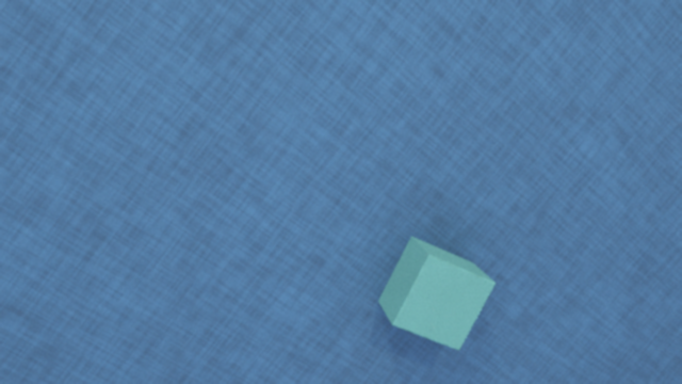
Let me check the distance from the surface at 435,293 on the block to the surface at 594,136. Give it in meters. approx 0.116 m
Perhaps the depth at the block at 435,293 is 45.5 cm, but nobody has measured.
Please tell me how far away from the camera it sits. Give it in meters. 0.257 m or so.
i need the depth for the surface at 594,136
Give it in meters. Somewhere near 0.284 m.
